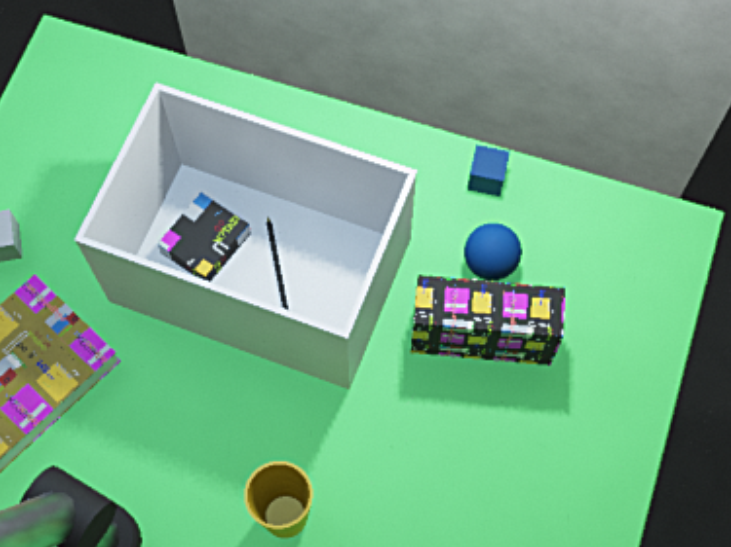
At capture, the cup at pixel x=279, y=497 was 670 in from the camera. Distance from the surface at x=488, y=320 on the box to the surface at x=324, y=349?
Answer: 7 in
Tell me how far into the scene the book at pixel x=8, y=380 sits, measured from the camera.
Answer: 50.3 in
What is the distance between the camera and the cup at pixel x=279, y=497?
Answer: I think there's been a mix-up: it looks like 49.3 in, not 670 in.
